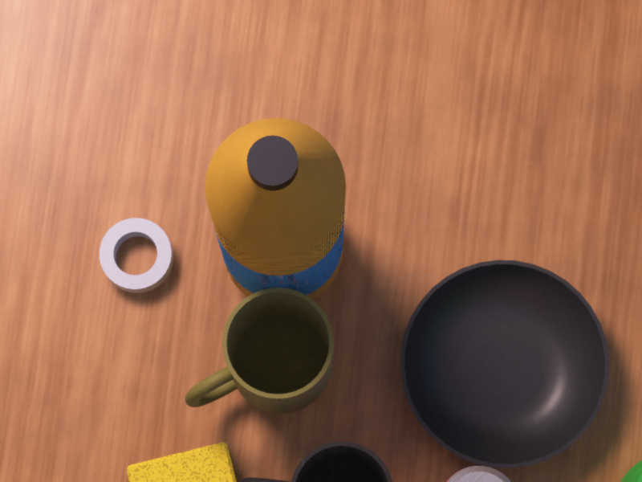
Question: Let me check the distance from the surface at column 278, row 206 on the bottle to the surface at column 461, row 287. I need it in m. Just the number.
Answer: 0.28

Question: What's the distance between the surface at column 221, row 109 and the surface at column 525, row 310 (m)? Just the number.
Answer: 0.27

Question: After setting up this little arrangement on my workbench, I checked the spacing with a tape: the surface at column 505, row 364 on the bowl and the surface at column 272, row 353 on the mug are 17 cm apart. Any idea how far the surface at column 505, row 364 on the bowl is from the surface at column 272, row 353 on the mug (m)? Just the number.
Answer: 0.17

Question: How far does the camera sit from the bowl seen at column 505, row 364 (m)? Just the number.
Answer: 1.48

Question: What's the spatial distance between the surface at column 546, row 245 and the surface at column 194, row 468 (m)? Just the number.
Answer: 0.31

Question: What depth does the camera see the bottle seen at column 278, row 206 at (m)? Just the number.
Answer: 1.23

